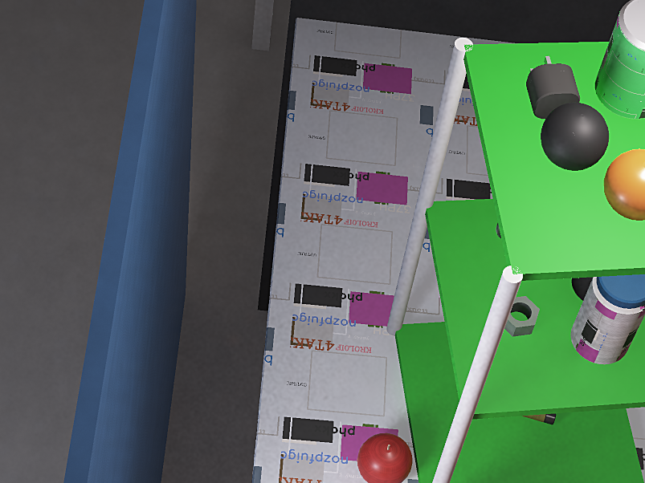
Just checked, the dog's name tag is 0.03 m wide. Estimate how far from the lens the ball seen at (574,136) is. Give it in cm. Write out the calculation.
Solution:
Actual size ≈ 6.5 cm
Endpoints: (540, 136), (608, 136)
Size in the image = 608 − 540 = 68 px
Focal length ≈ 1600 px
Distance from the camera = focal length × actual size ÷ size in the image = 1600 × 6.5 ÷ 68 = 152.9 cm
